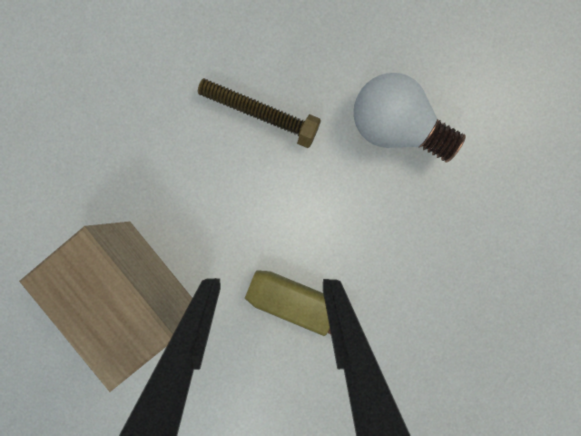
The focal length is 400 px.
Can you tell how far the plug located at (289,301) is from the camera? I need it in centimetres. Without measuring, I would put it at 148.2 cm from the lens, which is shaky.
17.8 cm.
